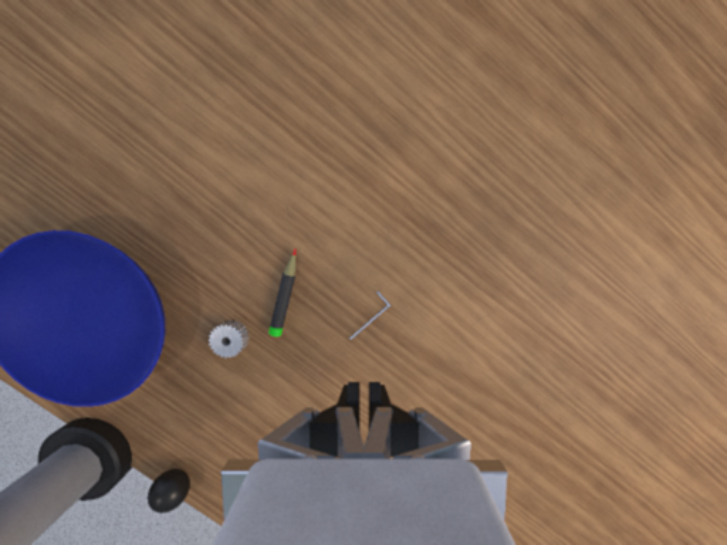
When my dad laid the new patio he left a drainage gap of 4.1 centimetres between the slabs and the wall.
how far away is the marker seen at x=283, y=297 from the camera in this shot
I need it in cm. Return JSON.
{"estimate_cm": 30.2}
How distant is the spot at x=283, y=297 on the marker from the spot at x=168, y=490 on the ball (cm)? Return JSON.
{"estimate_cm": 23.9}
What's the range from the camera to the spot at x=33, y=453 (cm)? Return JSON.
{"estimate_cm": 116}
